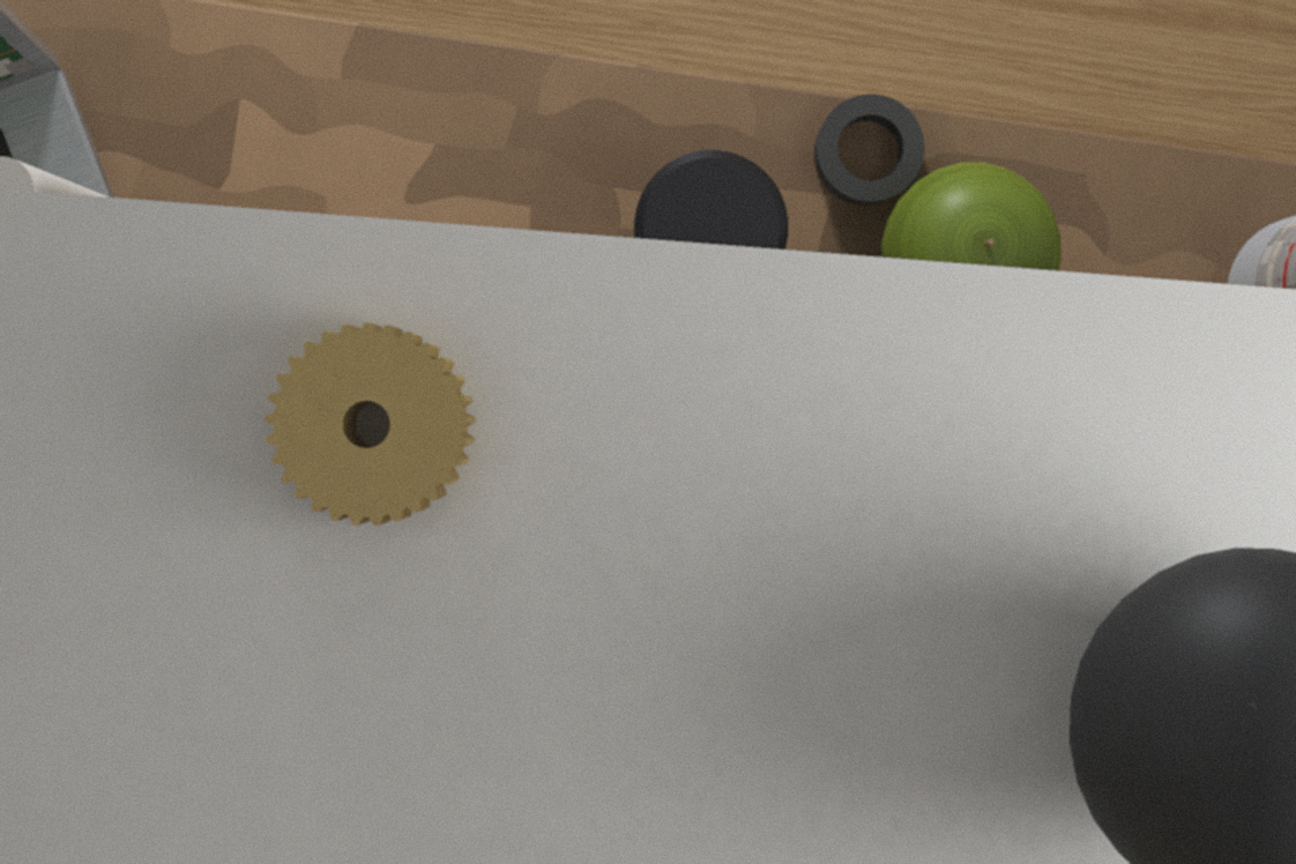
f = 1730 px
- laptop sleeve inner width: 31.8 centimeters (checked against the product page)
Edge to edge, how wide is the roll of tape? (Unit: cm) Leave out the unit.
5.5
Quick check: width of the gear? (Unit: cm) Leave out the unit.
3.8
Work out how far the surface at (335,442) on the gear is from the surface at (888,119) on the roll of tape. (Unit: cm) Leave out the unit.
55.5
